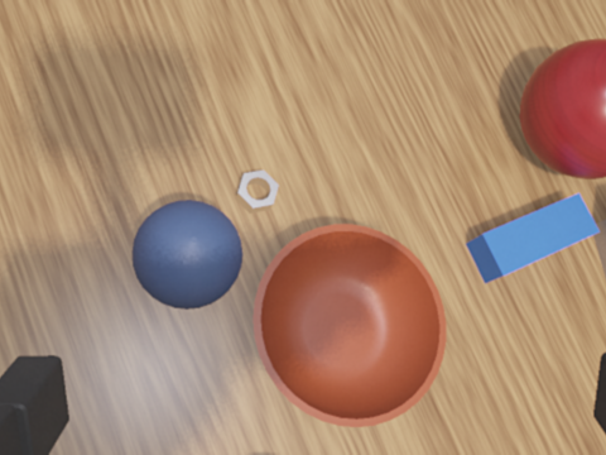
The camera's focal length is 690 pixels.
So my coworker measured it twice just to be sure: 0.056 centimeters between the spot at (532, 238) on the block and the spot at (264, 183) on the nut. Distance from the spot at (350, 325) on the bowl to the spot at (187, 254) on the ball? 8.5 centimeters
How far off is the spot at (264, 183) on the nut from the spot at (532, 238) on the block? About 12.7 centimeters, going by the photo. Is 0.056 centimeters a typo?
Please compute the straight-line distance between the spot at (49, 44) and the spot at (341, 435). 21.1 centimeters
